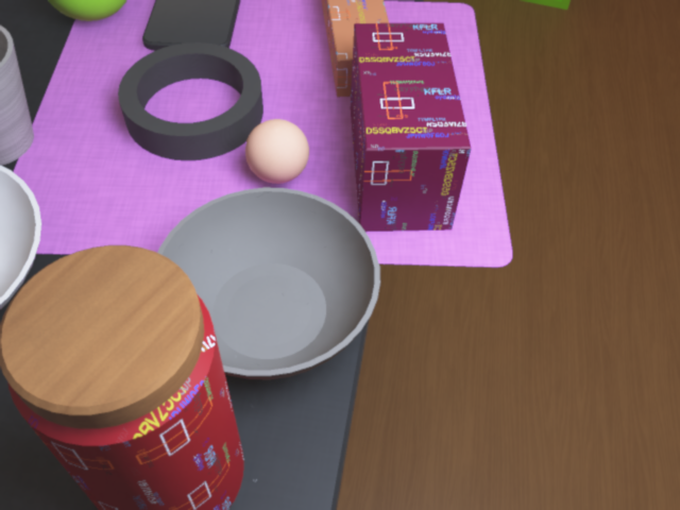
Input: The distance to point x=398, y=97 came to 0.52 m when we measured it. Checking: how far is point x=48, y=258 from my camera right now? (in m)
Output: 0.539 m
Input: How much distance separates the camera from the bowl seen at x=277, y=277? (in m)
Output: 0.527 m
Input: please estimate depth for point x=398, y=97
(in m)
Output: 0.52 m
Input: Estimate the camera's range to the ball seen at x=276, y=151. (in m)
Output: 0.551 m
